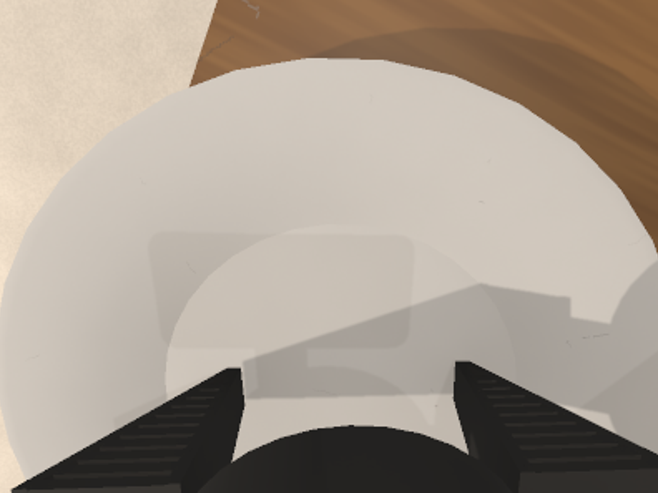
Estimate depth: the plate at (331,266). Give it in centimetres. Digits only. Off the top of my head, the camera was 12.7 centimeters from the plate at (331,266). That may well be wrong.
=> 15.1
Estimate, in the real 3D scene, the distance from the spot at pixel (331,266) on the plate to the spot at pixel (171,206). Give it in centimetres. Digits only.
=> 4.5
